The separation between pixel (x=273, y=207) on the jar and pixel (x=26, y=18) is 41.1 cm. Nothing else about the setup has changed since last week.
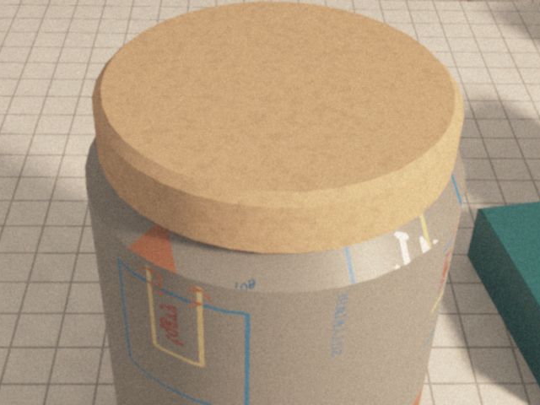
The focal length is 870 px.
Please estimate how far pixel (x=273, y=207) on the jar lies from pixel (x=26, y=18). 41.1 cm
